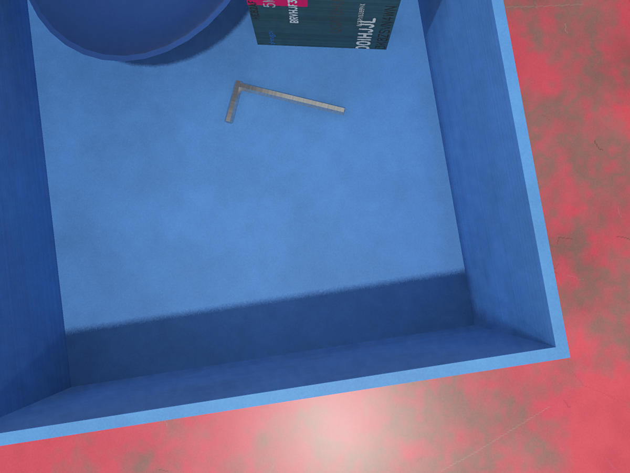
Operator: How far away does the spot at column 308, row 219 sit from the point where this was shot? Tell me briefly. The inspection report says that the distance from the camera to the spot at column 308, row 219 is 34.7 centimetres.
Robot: Using the given value, 34.7 centimetres.
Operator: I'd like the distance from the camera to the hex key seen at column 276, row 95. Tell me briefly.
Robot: It's 34.9 centimetres away.
